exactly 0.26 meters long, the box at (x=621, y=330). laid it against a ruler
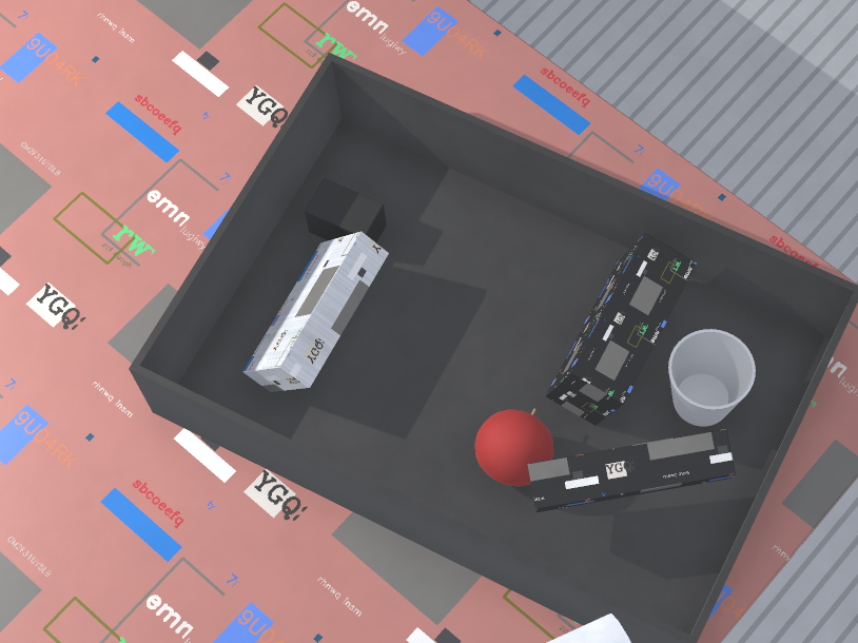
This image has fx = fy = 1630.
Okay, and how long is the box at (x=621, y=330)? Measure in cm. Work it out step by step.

True size: about 26.0 cm (given)
Answer: 26.0 cm
